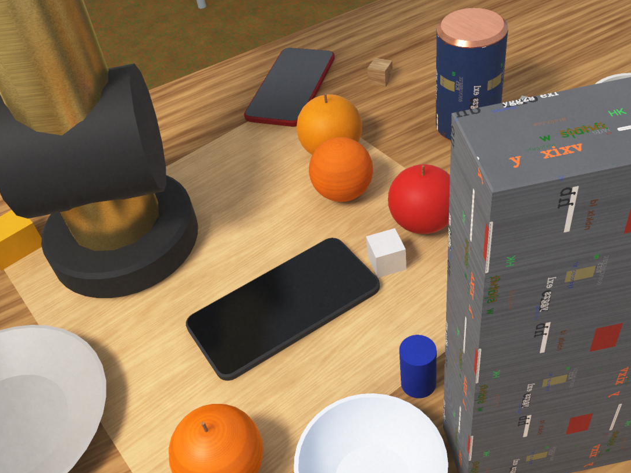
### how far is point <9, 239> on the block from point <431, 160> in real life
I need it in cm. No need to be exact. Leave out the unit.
42

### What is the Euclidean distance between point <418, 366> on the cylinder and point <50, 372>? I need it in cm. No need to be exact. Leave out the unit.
31

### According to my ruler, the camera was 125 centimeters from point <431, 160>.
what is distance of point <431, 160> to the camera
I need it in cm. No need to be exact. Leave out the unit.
125

